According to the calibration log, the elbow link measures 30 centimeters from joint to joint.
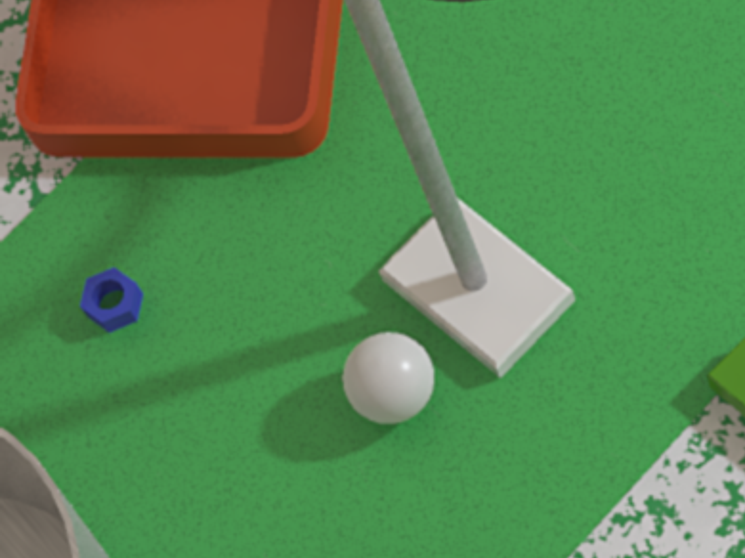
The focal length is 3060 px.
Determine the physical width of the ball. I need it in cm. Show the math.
Depth ≈ 143.3 cm
Endpoints: (344, 378), (432, 378)
Apparent size = 432 − 344 = 88 px
Physical size = depth × apparent size / focal length = 143.3 × 88 / 3060 = 4.1 cm
